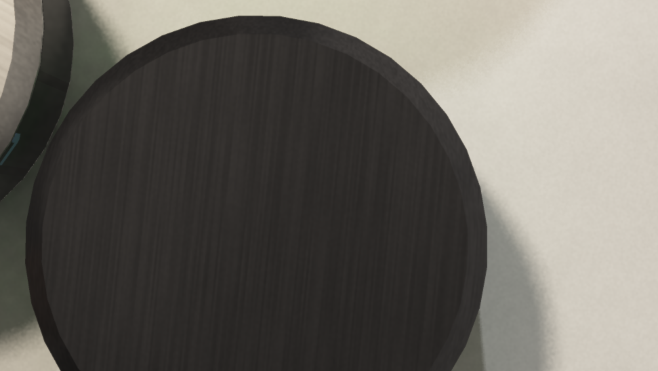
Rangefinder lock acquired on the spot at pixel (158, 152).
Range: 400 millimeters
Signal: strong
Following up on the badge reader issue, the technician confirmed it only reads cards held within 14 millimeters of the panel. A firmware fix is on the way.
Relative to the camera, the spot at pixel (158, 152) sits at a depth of 400 millimeters.
